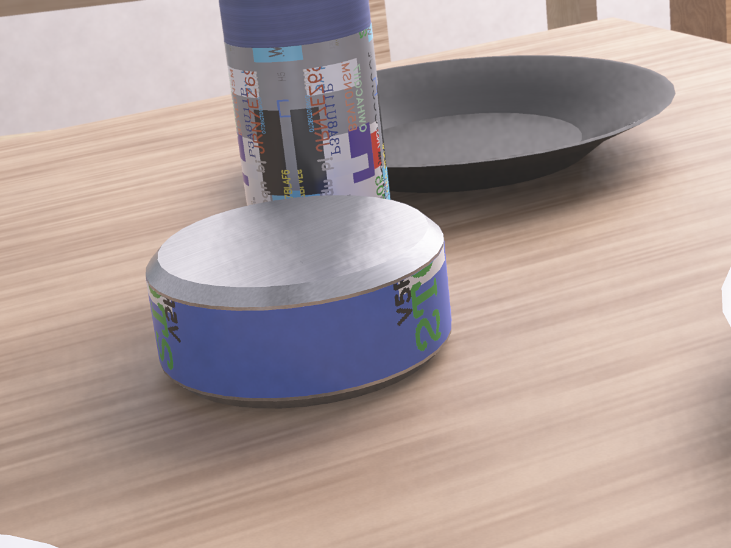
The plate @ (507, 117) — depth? 649 millimetres
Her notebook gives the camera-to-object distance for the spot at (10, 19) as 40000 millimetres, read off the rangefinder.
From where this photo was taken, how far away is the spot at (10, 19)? That 40000 millimetres doesn't fit this picture. I'd estimate 3014 millimetres.
